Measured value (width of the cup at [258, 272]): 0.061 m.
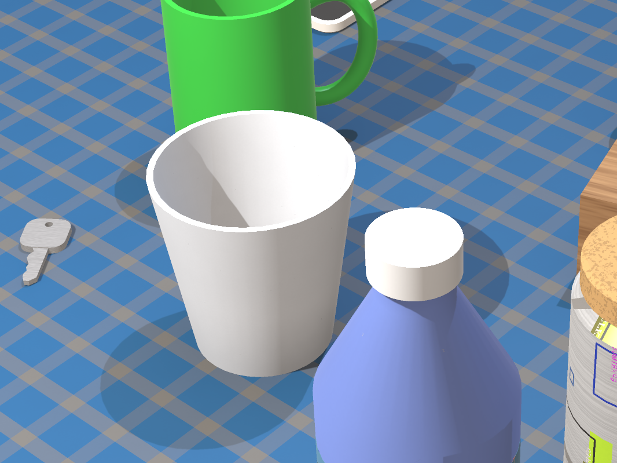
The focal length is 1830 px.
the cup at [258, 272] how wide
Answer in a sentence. For the cup at [258, 272], the width is 0.061 m.
